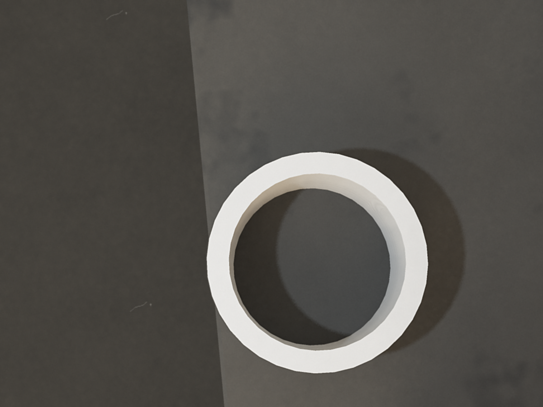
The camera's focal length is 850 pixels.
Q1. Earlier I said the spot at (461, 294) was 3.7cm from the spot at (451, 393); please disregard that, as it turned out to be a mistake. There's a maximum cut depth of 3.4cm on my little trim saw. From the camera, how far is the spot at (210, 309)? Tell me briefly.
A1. The depth is 102.7cm.

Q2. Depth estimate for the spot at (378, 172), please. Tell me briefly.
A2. I'd estimate 37cm.

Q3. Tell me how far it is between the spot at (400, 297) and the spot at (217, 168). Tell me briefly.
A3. The distance is about 11.4cm.

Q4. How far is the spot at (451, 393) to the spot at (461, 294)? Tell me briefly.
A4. About 4.7cm, straight-line.

